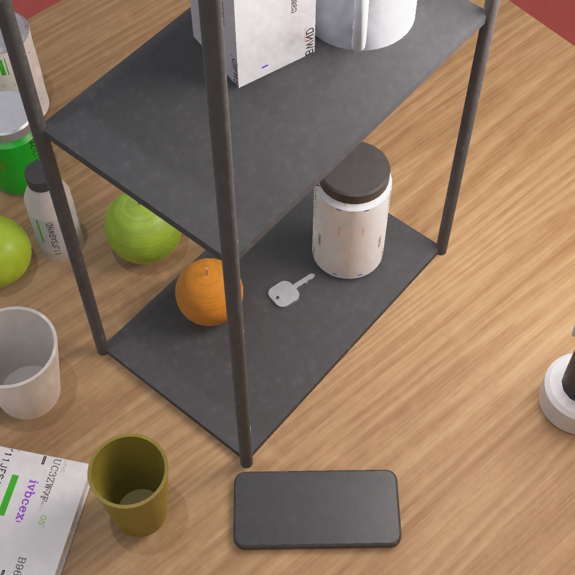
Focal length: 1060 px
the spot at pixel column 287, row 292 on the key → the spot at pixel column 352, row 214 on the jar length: 0.13 m
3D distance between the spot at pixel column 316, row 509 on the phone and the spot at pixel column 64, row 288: 0.35 m
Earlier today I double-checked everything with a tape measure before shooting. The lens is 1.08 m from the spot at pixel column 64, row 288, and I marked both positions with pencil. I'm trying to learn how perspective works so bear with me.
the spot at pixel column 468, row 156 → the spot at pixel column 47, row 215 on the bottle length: 0.46 m
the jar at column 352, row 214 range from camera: 0.98 m
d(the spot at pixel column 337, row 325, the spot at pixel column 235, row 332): 0.29 m
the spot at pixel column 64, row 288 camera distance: 1.08 m
